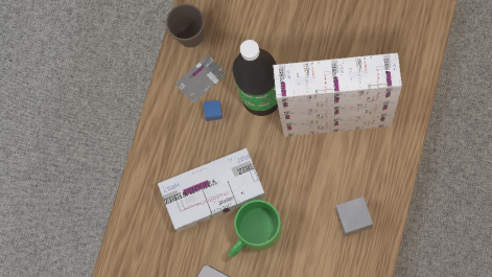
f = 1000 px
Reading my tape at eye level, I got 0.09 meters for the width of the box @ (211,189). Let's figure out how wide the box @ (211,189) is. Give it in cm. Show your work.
Actual size: about 9.0 cm, as given
There's nothing to calculate: the width is 9.0 cm.
